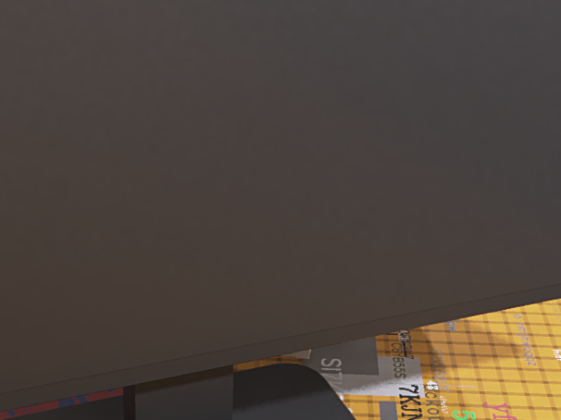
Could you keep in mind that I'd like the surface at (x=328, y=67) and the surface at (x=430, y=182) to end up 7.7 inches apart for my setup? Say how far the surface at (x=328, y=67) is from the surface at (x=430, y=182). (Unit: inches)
3.8
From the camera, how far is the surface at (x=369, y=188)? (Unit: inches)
23.7
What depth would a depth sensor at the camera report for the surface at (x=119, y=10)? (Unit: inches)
20.1
